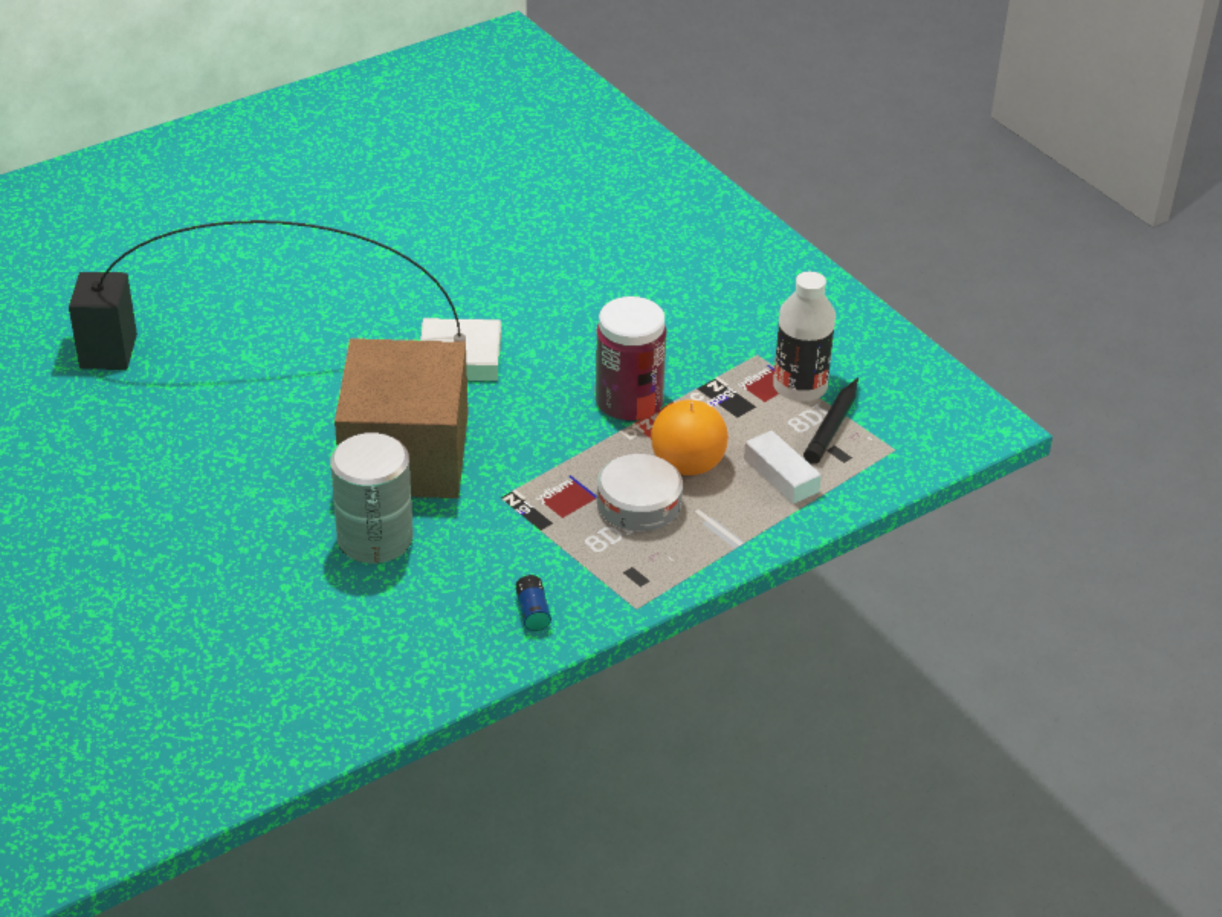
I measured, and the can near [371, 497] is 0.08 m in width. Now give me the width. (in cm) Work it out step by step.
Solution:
Physical span = 8.0 cm (given)
So the width is 8.0 cm.
